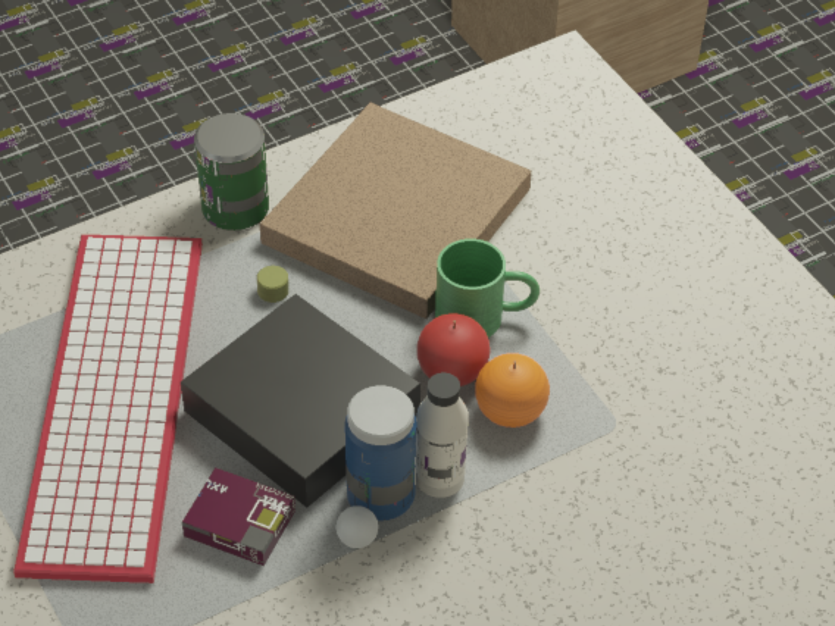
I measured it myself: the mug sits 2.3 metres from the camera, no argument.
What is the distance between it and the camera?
2.3 metres
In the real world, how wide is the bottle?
0.06 metres
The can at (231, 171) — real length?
0.15 metres
